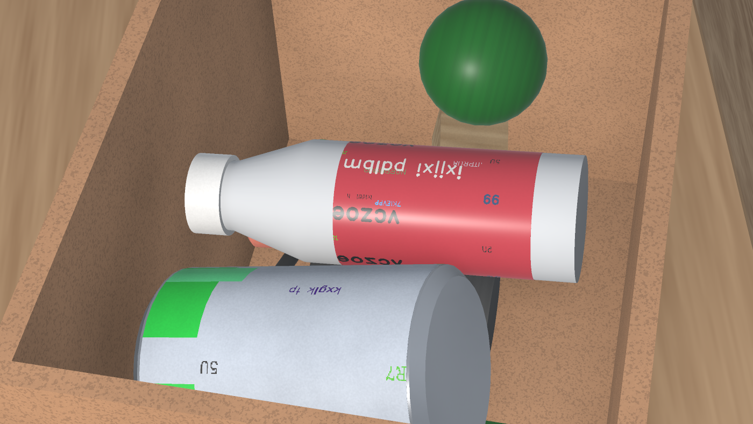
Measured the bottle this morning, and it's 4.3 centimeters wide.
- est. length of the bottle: 14.4 centimeters
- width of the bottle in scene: 4.3 centimeters
